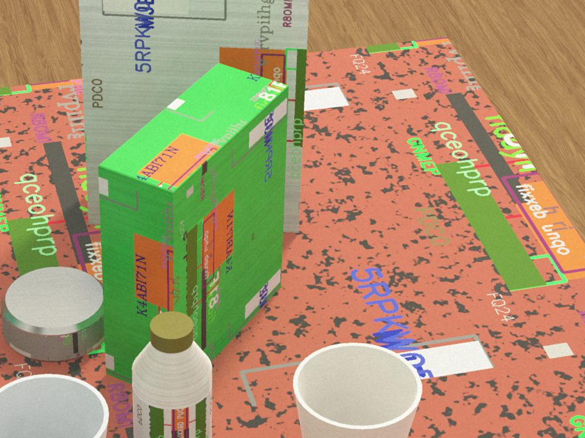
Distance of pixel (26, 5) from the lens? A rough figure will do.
359 centimetres
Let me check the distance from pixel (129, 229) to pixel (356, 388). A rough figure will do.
20 centimetres
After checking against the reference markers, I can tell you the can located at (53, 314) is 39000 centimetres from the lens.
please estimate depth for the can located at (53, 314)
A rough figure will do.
Roughly 138 centimetres. The 39000 centimetres figure must have the wrong number or unit.
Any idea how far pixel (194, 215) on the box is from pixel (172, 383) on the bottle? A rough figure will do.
13 centimetres
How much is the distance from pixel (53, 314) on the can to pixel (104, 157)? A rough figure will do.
17 centimetres
